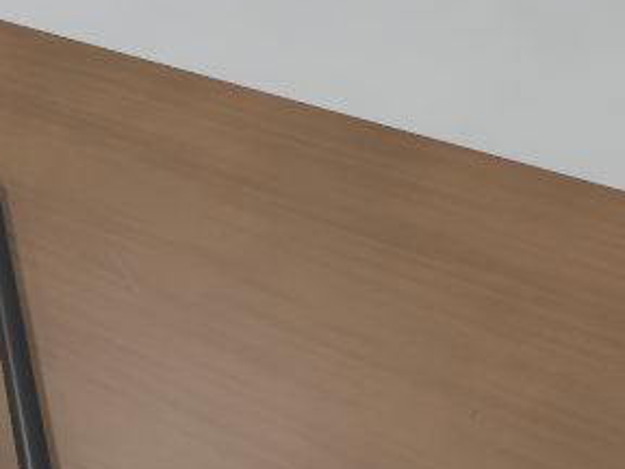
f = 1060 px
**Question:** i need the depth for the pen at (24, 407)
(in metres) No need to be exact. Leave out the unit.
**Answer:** 0.25

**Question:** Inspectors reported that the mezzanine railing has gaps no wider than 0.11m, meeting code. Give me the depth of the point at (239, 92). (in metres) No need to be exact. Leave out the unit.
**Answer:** 0.3

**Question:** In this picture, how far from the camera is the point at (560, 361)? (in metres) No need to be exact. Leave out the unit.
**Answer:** 0.22

